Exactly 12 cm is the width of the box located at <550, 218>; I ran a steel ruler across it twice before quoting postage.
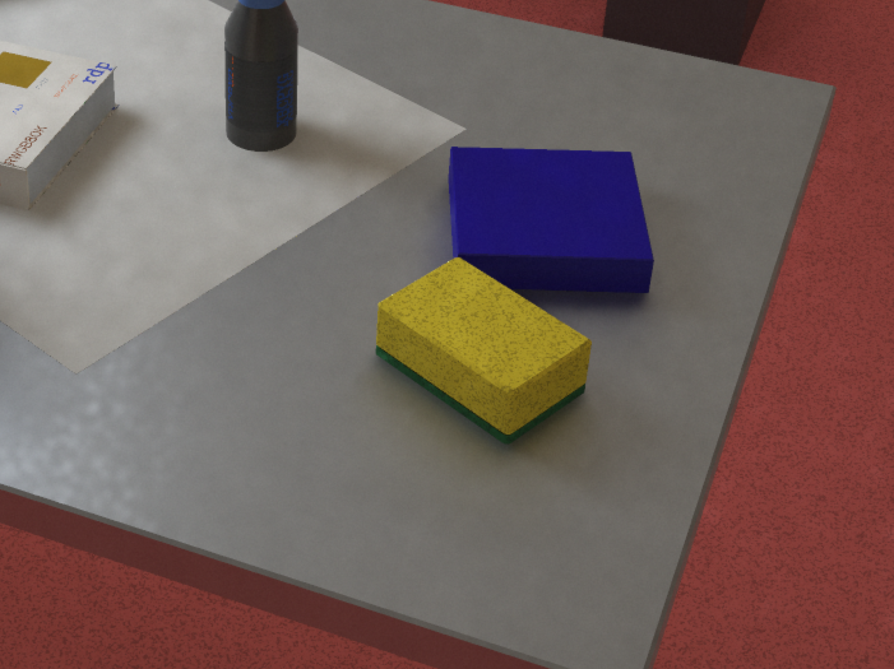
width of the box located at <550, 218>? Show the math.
Actual span = 12.0 cm (as stated)
There's nothing to calculate: the width is 12.0 cm.
